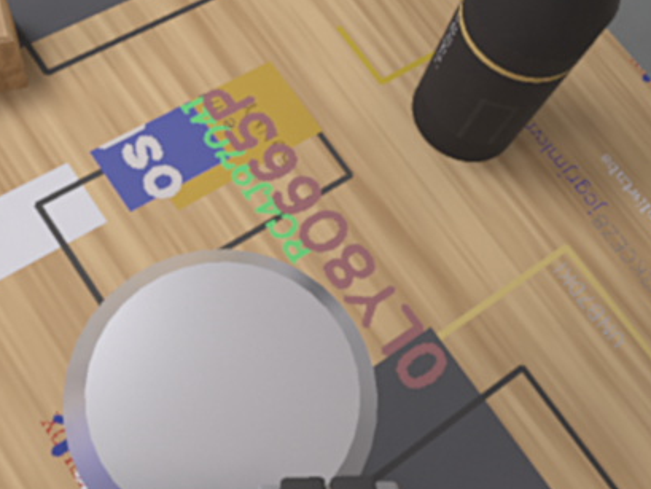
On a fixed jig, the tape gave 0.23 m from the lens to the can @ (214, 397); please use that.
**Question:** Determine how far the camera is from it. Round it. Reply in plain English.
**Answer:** Relative to the camera, the can @ (214, 397) sits at a depth of 0.23 m.

